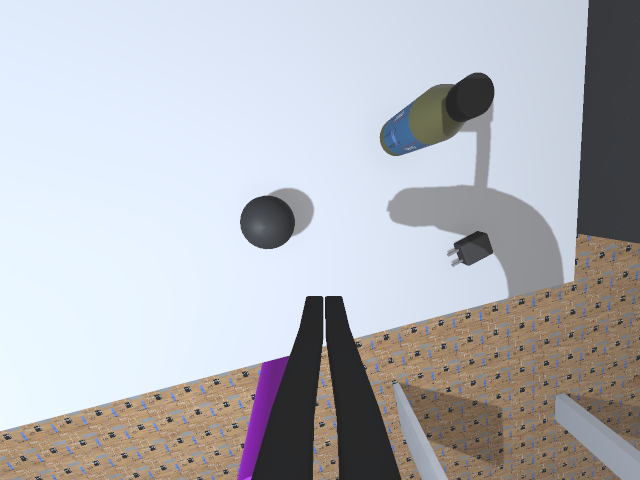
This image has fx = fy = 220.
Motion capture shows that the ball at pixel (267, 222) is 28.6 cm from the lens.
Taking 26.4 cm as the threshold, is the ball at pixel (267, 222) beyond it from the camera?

Yes

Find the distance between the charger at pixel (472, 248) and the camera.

37.9 cm

